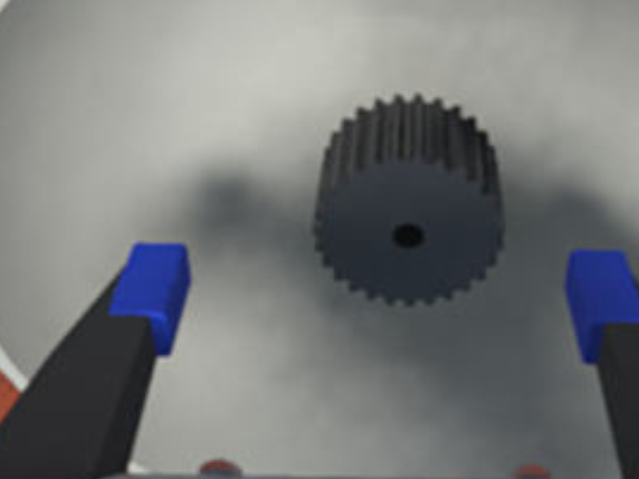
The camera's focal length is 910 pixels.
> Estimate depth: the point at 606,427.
Somewhere near 190 millimeters.
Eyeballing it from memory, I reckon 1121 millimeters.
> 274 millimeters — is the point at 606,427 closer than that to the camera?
yes
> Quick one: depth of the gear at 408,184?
About 169 millimeters.
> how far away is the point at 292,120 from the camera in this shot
Roughly 189 millimeters from the viewpoint.
